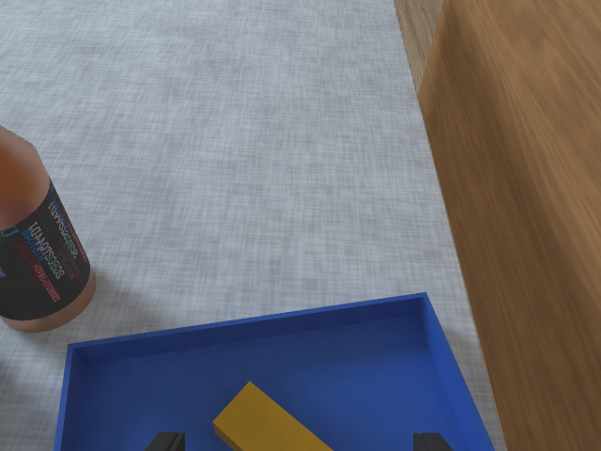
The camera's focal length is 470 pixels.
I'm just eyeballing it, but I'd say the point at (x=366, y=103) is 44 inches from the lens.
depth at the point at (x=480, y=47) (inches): 29
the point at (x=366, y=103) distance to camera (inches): 19
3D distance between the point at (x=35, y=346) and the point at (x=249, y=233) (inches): 6
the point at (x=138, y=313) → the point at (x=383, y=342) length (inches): 6
